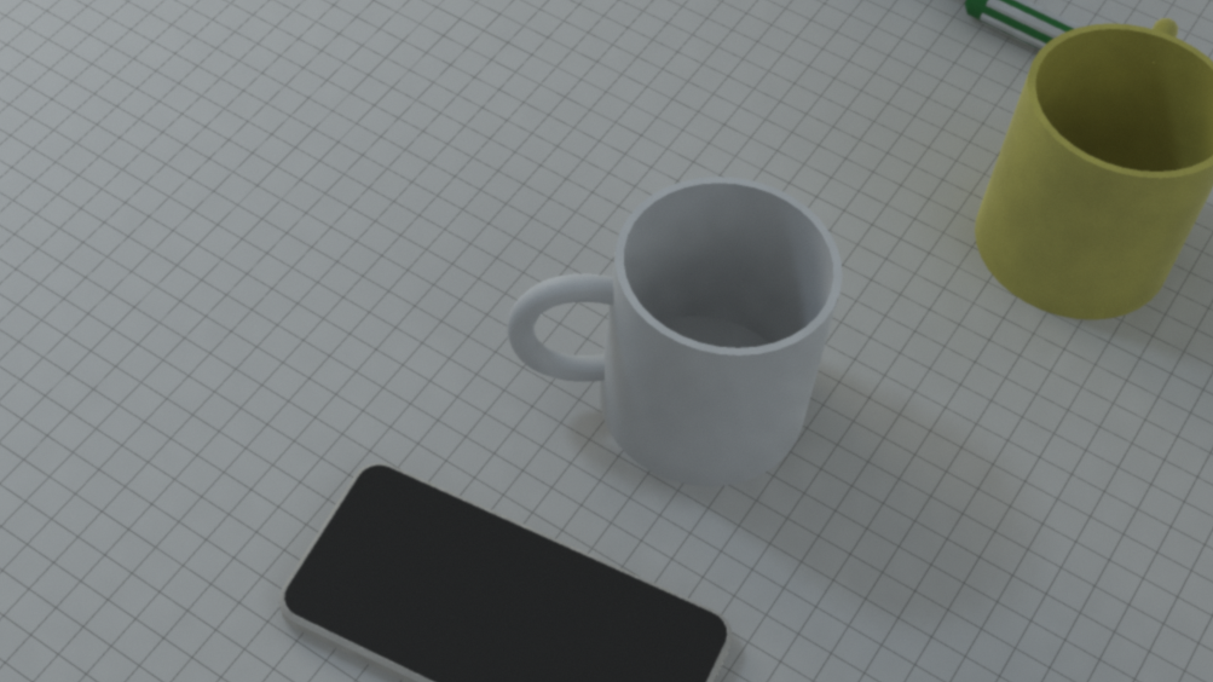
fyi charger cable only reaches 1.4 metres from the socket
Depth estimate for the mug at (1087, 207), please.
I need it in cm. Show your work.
Real size ≈ 12.4 cm
Edge pixels: (1032, 305), (1174, 21)
Apparent size = √((1174 − 1032)² + (305 − 21)²) = 318 px
Focal length ≈ 1840 px
Distance from the camera = focal length × real size ÷ apparent size = 1840 × 12.4 ÷ 318 = 71.7 cm
